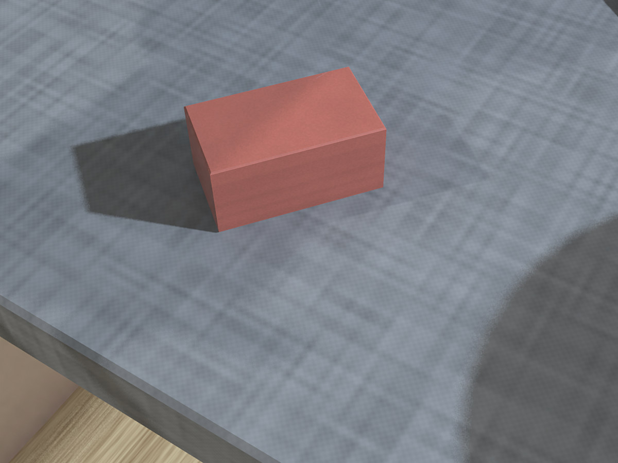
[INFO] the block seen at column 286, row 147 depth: 27.2 centimetres
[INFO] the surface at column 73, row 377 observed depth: 27.9 centimetres
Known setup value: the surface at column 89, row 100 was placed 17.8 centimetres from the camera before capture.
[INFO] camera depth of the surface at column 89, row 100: 17.8 centimetres
